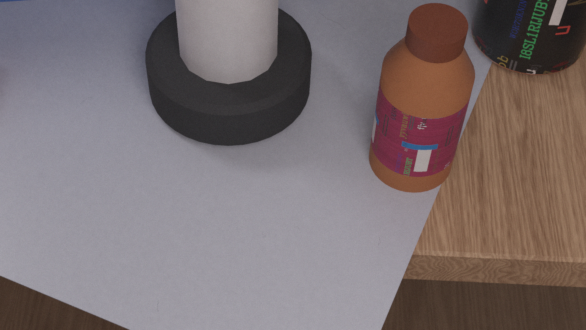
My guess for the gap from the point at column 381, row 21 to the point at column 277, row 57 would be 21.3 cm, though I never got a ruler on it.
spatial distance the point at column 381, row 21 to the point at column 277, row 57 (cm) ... 10.5
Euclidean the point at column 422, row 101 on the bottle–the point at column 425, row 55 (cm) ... 2.5
